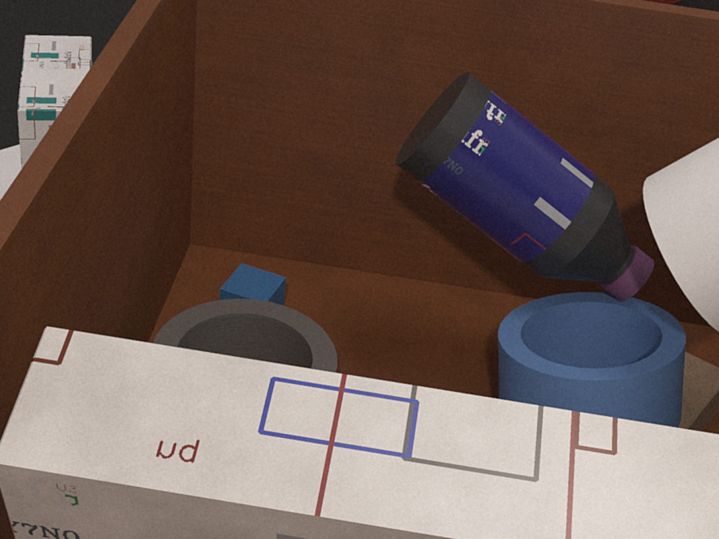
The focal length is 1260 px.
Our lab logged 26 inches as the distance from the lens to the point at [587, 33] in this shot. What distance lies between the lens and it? 26 inches
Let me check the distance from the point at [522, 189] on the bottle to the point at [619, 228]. 2.2 inches
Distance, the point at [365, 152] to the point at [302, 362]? 5.4 inches
